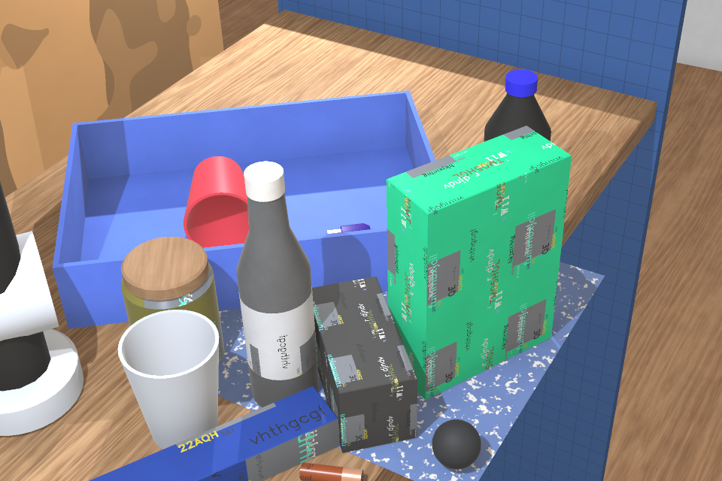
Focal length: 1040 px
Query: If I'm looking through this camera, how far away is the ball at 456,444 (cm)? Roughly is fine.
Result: 83 cm or so.
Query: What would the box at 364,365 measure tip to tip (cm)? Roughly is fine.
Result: Roughly 15 cm.
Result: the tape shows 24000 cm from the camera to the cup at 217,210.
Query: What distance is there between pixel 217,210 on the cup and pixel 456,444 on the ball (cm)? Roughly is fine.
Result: 42 cm or so.
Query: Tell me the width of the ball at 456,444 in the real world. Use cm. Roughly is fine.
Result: About 4 cm across.
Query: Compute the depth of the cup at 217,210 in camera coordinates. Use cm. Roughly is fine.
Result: Roughly 112 cm. The 24000 cm figure must have the wrong number or unit.
